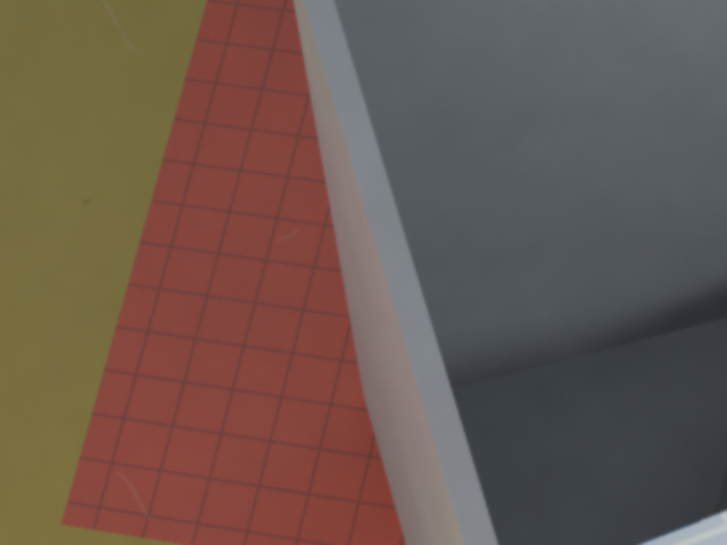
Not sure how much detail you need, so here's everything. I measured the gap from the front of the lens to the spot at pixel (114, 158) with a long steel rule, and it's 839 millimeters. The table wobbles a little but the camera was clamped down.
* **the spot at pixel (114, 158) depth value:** 839 millimeters.
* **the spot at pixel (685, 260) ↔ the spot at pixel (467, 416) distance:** 63 millimeters.
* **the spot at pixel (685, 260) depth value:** 772 millimeters.
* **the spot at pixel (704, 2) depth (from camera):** 686 millimeters.
